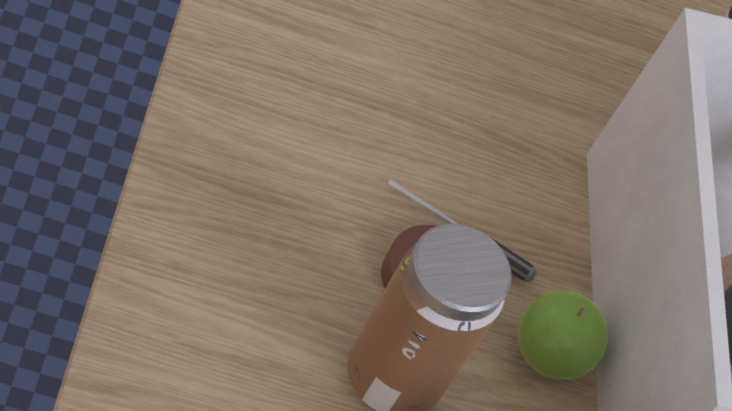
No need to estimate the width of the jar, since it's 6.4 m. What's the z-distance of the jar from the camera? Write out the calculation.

6.4 m can't be right, so I'll go by the picture.
Actual size ≈ 6.4 cm
Edge pixels: (384, 291), (473, 350)
Size in the image = sqrt((473 - 384)^2 + (350 - 291)^2) = 107 px
Focal length ≈ 1810 px
Distance = focal length * actual size / size in the image = 1810 * 6.4 / 107 = 108.3 cm
